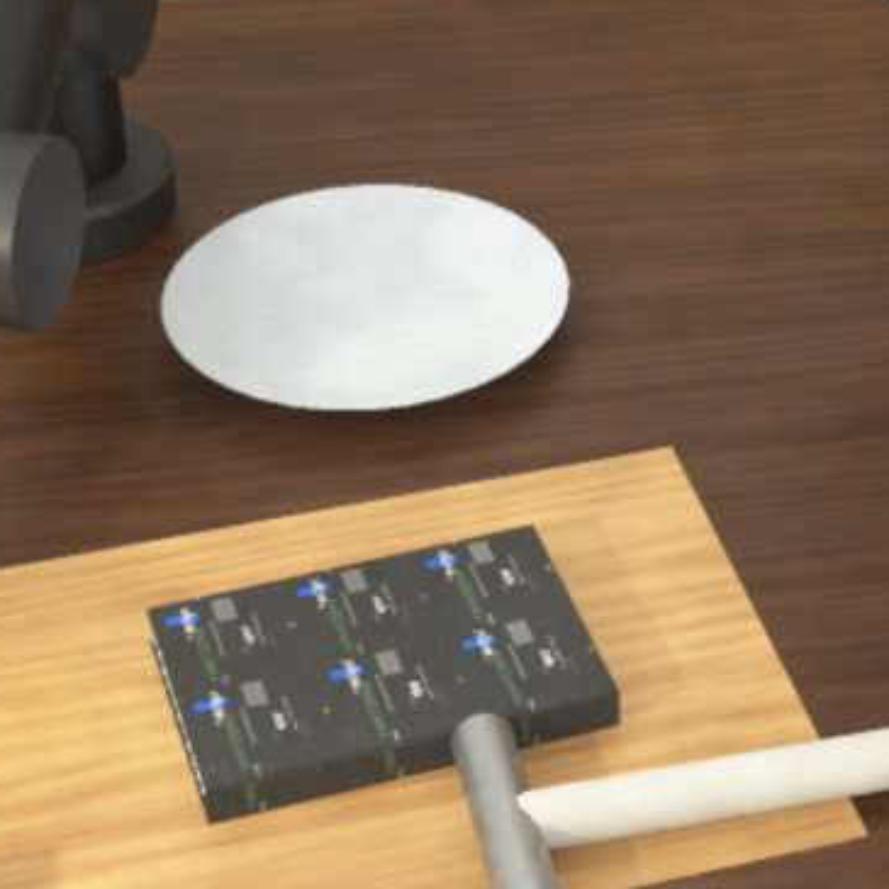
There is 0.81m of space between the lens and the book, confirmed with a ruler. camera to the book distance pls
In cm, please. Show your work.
Distance ~ 81.0 cm (from the question)
No estimate is needed, so the answer is 81.0 cm.
